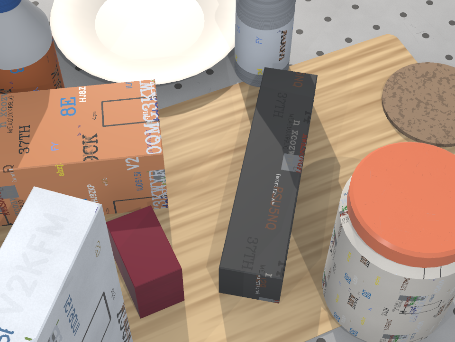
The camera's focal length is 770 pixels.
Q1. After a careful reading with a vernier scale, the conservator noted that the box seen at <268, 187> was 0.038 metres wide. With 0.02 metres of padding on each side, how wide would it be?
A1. 0.078 metres

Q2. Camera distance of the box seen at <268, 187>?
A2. about 0.485 metres

